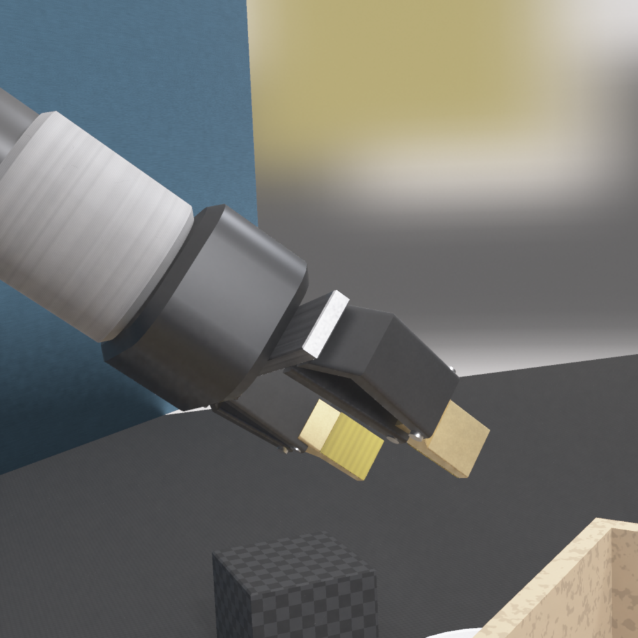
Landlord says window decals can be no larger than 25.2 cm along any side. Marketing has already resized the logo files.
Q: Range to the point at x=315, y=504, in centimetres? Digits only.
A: 338
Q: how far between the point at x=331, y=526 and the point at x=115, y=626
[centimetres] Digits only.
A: 85.6
